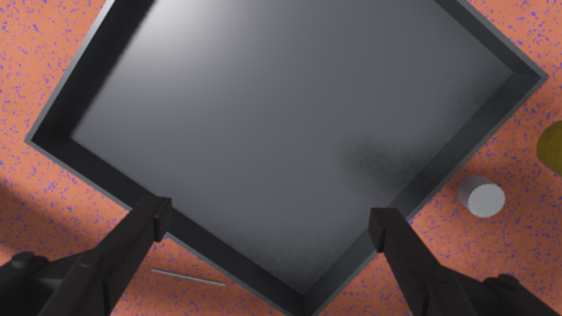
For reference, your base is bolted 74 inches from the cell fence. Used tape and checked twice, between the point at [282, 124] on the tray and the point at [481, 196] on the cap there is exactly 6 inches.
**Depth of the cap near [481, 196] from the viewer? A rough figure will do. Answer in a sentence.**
The depth is 12 inches.

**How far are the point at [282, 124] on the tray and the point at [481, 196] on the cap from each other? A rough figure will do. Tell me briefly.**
6 inches, as you mentioned.

